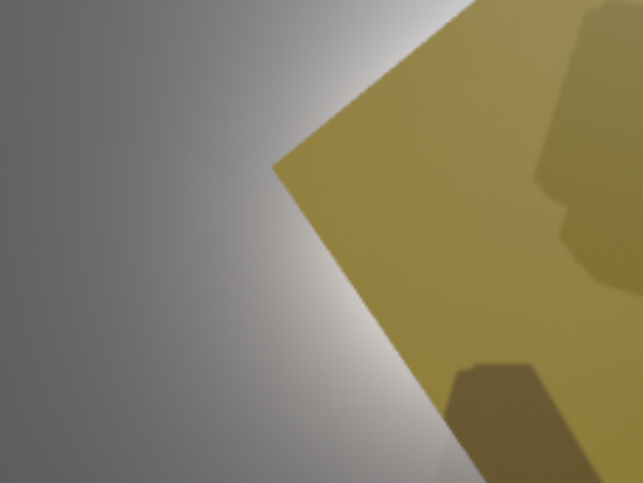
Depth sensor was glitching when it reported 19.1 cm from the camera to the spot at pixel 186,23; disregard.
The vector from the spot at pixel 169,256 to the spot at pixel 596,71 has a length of 7.9 cm.
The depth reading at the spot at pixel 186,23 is 21.9 cm.
